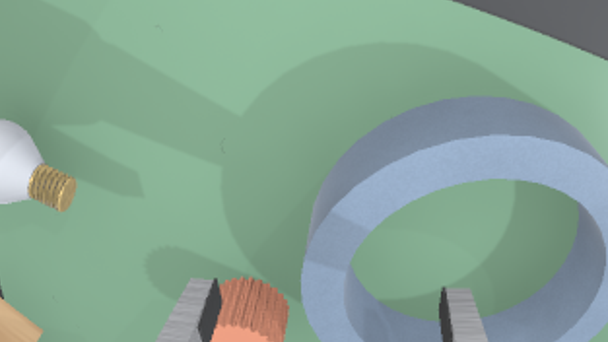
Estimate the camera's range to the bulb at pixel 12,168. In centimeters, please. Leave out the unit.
13.1
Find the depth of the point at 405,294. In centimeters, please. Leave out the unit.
16.2
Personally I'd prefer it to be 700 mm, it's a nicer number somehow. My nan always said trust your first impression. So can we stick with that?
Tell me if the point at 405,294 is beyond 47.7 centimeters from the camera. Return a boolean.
false
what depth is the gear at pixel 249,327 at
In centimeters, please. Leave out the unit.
14.7
